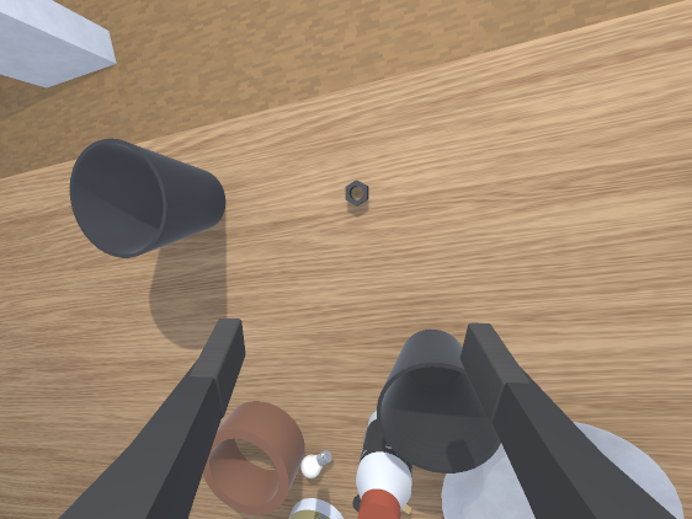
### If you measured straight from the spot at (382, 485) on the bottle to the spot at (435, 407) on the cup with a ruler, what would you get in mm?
76 mm

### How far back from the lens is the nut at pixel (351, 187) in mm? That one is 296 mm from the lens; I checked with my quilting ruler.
296 mm

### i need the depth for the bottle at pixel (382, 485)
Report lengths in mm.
252 mm

